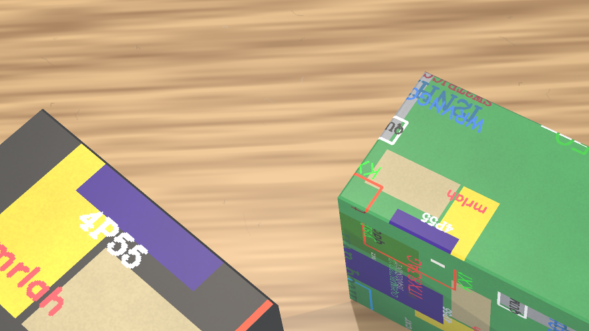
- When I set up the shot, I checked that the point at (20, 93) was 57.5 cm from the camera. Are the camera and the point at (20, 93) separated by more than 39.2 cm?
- yes
